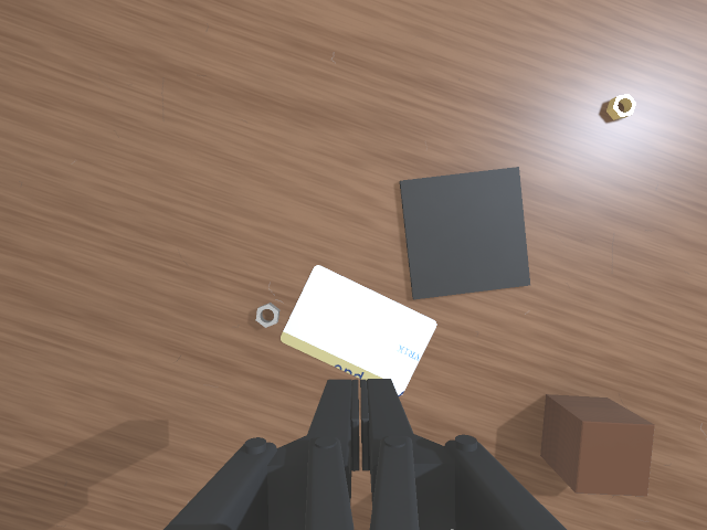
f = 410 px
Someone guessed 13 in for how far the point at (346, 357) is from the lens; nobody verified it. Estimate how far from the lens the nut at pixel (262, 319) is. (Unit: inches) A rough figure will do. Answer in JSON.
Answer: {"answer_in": 10}
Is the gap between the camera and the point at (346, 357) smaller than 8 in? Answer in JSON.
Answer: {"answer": false}
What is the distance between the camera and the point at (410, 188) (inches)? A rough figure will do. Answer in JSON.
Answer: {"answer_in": 10}
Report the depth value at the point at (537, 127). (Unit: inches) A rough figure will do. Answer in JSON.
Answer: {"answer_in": 10}
